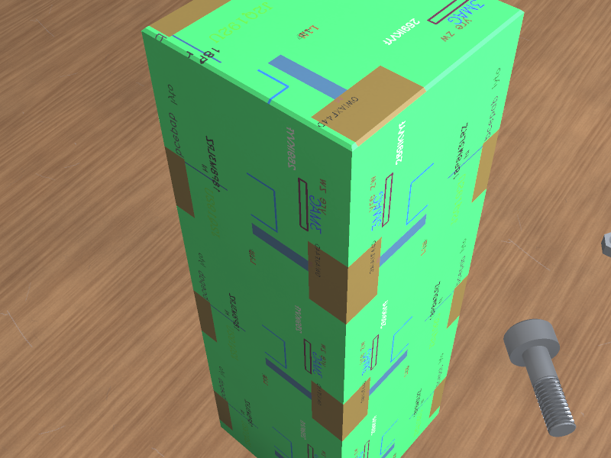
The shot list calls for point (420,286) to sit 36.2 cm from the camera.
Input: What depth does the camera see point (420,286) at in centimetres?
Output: 24.6
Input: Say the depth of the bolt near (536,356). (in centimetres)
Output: 35.3
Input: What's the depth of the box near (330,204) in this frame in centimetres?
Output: 18.5
